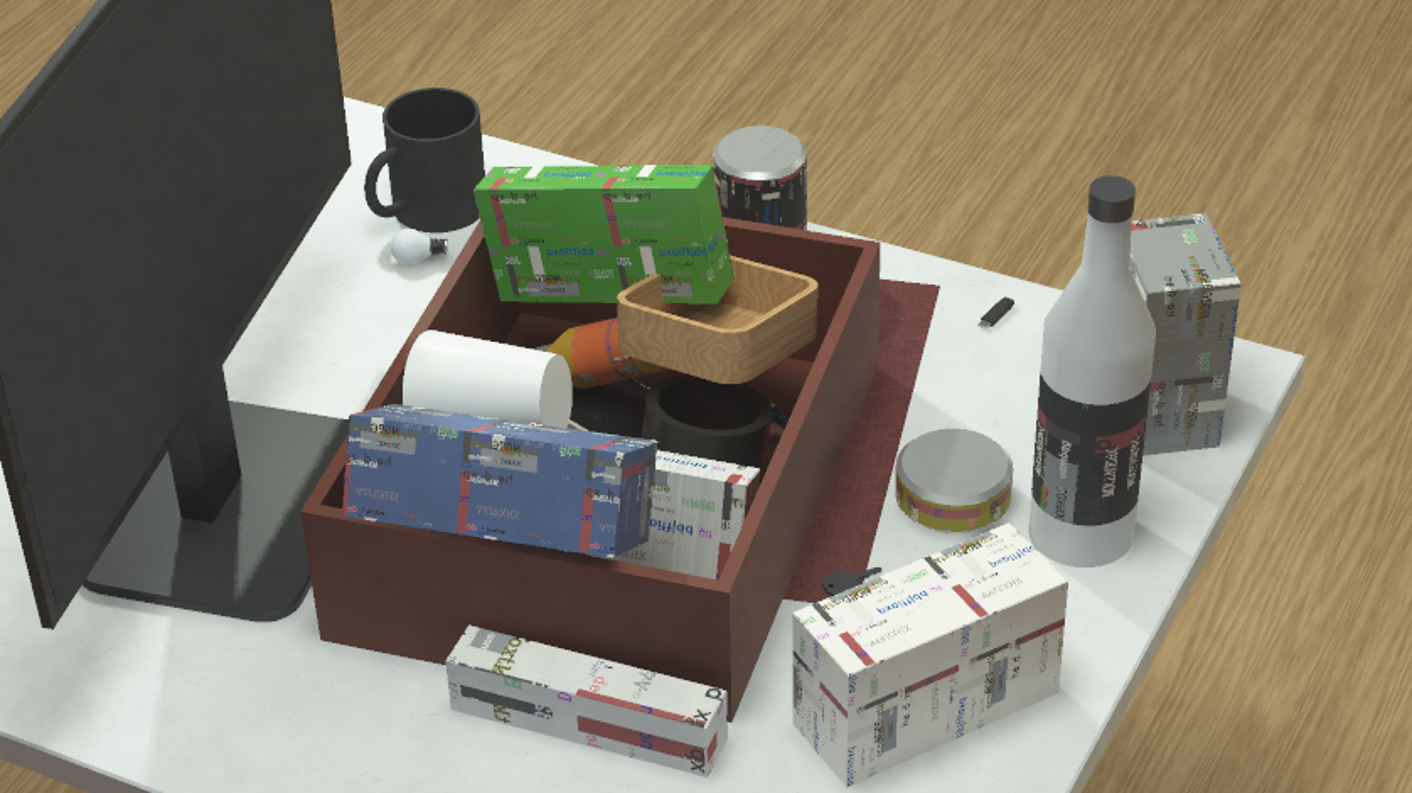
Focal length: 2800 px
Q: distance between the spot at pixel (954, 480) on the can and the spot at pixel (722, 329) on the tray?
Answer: 0.2 metres
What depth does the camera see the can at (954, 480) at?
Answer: 2.02 metres
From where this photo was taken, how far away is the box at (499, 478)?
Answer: 1.84 metres
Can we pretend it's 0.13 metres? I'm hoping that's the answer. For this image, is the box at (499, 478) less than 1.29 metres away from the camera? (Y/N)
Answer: N
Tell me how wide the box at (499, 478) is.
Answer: 0.08 metres
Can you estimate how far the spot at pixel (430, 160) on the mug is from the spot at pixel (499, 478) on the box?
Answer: 0.52 metres
